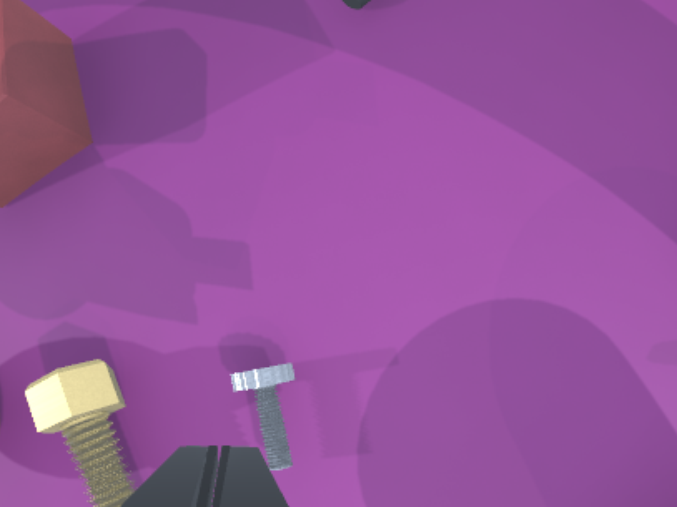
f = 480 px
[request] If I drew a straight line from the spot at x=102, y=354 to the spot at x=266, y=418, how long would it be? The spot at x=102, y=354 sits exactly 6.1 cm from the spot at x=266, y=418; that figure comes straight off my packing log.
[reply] 6.1 cm.
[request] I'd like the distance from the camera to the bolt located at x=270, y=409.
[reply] Approximately 11.3 cm.
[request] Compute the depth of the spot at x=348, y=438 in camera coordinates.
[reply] Approximately 11.8 cm.
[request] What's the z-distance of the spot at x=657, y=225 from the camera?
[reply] Approximately 11.3 cm.
